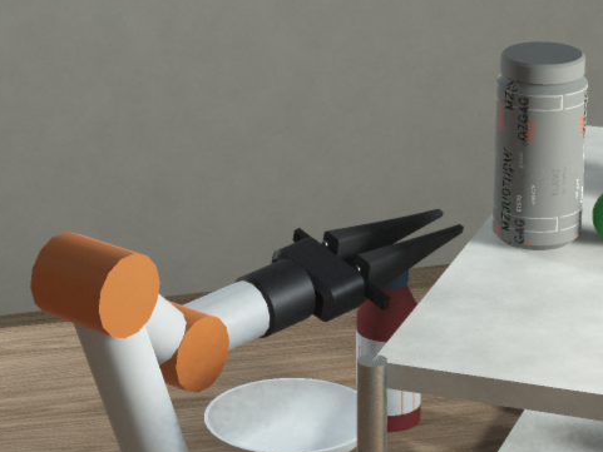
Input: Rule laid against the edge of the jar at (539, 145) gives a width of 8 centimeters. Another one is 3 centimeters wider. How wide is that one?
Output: 11 centimeters
